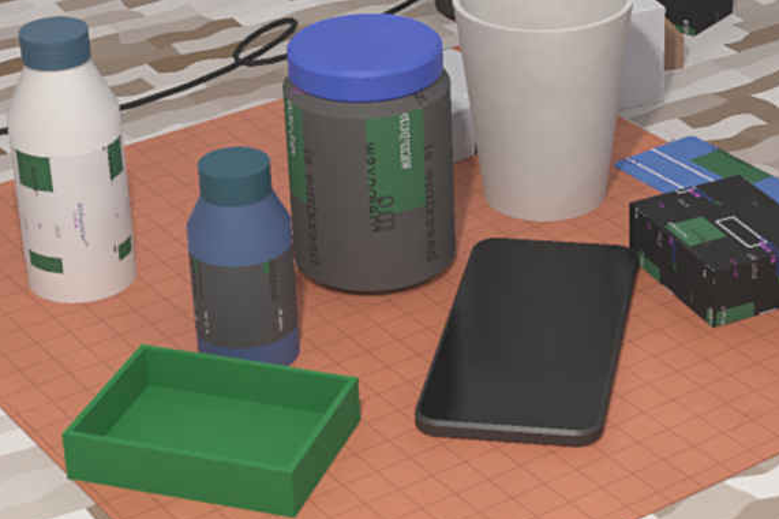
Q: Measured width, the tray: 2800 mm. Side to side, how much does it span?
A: It looks closer to 104 mm, so I'd double-check that 2800 mm.
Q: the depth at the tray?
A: 891 mm.
